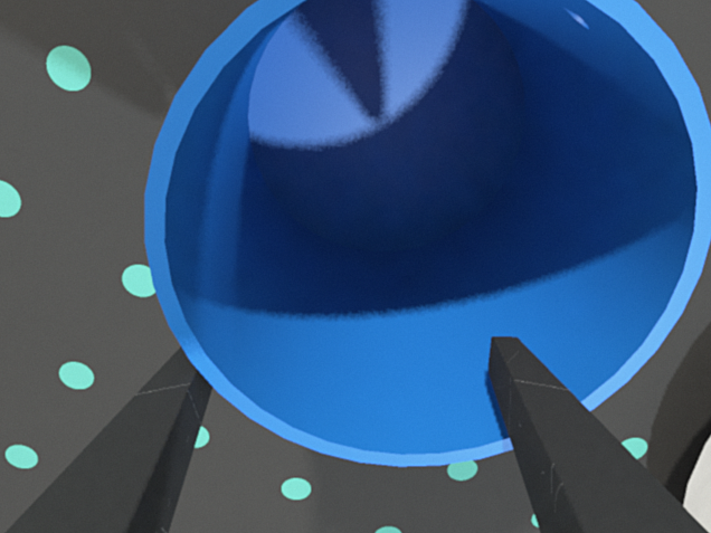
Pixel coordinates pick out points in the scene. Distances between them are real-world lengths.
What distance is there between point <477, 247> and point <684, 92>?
93 mm
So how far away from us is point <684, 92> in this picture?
81 mm
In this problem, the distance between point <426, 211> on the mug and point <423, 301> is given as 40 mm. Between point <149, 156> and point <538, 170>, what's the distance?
124 mm
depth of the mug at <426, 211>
198 mm
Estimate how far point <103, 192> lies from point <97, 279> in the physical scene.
34 mm
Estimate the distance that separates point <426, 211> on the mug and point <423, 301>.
40 mm
